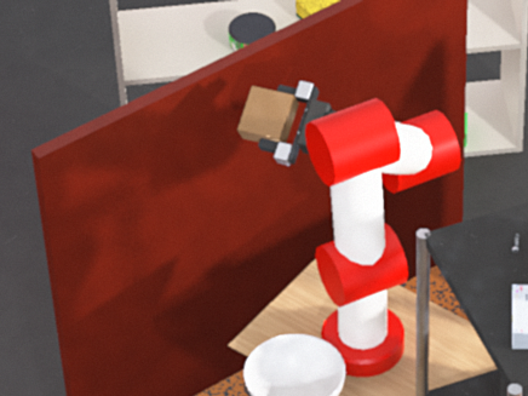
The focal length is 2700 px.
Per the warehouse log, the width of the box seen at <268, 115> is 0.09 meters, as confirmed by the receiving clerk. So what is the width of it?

0.09 meters

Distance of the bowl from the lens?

roughly 4.77 meters

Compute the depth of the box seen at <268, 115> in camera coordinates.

roughly 4.82 meters

